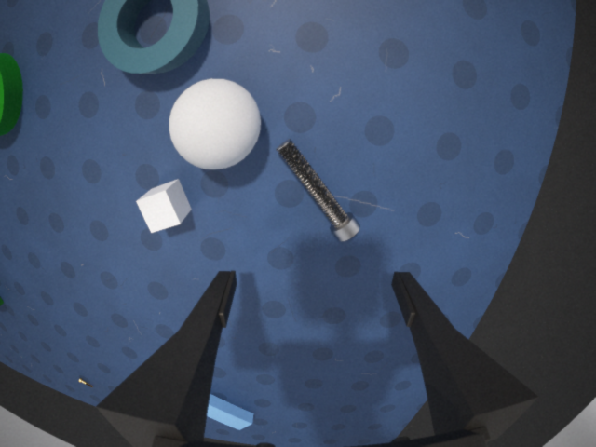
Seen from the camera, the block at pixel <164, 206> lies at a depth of 15.5 cm.
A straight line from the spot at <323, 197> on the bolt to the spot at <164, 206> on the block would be 8.5 cm long.
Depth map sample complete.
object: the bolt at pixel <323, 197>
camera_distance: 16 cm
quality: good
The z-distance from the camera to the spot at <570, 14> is 11.1 cm.
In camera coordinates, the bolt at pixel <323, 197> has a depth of 16 cm.
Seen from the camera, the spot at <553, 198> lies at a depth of 112.8 cm.
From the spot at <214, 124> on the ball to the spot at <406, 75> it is 10.1 cm.
